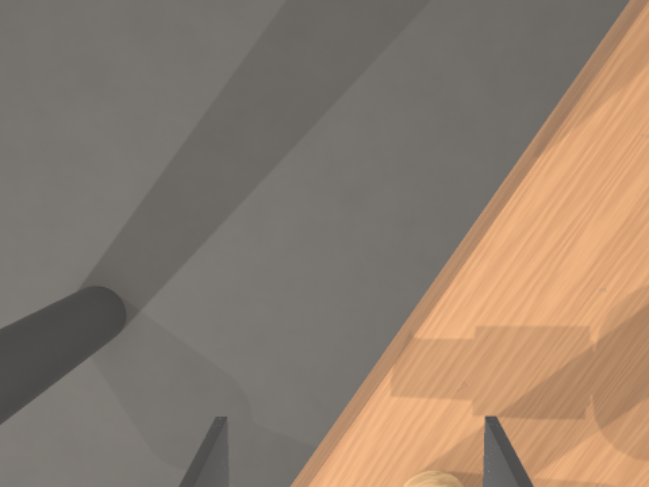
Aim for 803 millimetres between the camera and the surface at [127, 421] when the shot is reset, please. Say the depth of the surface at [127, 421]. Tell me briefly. Maybe 1024 millimetres.
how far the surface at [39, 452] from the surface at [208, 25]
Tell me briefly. Around 717 millimetres.
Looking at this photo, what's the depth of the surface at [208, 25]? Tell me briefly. Depth: 939 millimetres.
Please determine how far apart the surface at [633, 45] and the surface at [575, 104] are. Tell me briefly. 28 millimetres or so.
